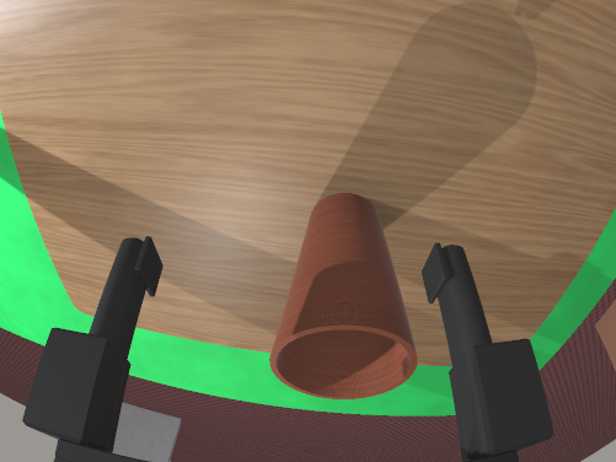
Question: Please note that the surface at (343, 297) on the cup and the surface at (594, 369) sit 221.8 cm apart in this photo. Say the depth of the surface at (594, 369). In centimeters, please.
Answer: The distance between the lens and the surface at (594, 369) is 147.7 cm.

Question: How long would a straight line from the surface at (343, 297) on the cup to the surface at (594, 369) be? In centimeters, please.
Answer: As the crow flies, the surface at (343, 297) on the cup to the surface at (594, 369) is 221.8 cm.

